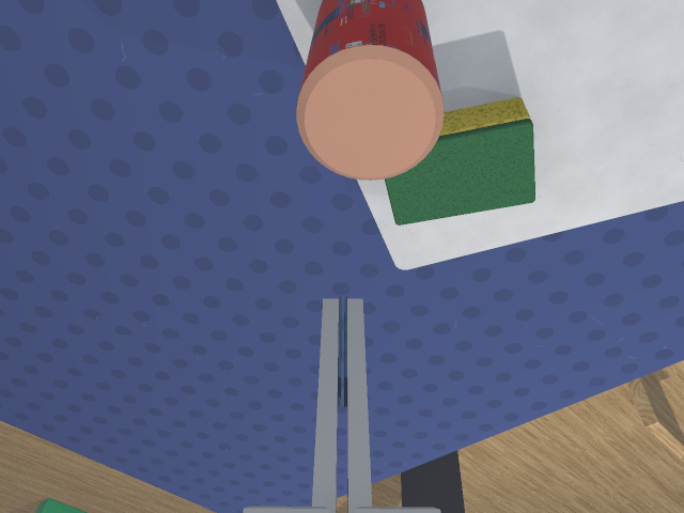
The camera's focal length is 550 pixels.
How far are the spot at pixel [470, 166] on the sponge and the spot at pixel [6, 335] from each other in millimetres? ~487 mm
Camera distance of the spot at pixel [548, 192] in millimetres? 409 mm, roughly.
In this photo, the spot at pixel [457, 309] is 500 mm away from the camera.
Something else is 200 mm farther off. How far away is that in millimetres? That comes to 700 mm.
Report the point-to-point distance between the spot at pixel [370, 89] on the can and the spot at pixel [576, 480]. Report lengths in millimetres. It comes to 2623 mm.
